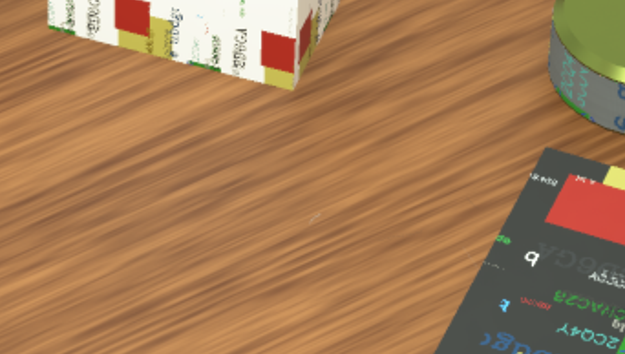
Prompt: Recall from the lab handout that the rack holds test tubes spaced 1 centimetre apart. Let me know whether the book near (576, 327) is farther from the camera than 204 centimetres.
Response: no

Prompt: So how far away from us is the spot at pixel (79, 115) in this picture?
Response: about 168 centimetres

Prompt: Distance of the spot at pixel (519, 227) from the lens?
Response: about 160 centimetres

